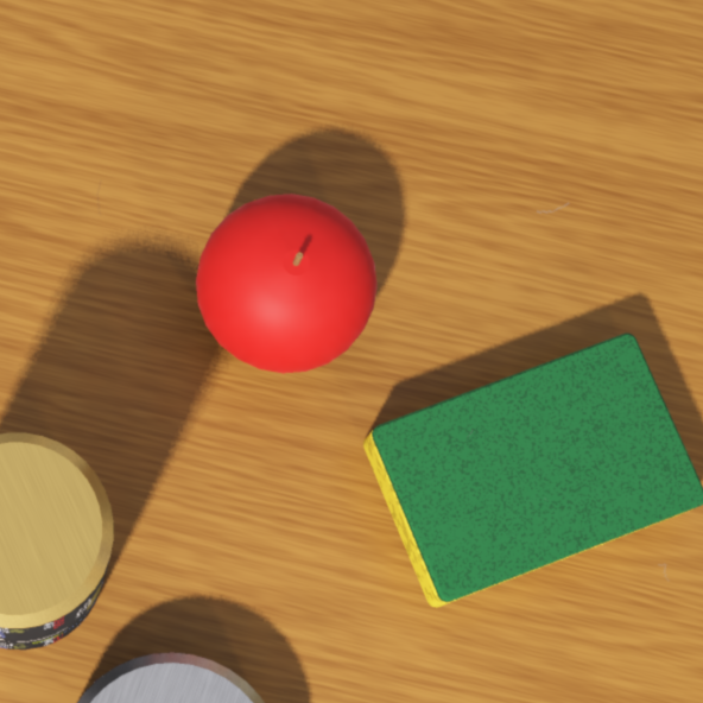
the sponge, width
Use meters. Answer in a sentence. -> It measures about 0.071 m.
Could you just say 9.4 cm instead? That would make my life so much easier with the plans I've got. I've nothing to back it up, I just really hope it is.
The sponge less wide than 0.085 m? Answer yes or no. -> Yes.
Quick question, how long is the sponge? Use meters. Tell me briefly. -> 0.114 m or so.
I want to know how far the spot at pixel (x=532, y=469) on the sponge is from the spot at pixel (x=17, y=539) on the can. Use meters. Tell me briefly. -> Close to 0.221 m.
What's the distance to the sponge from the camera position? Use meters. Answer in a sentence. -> Its depth is about 0.763 m.
